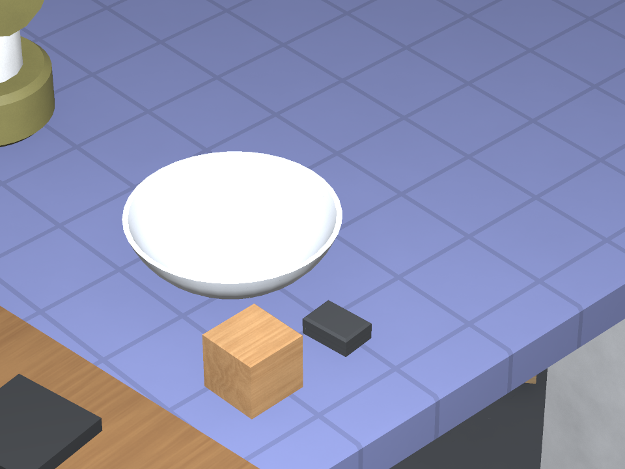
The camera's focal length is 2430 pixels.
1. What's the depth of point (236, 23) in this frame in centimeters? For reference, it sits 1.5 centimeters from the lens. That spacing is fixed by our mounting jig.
1.5 centimeters can't be right. It looks like about 150.4 centimeters.
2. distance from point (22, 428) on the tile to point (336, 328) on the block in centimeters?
roughly 17.2 centimeters
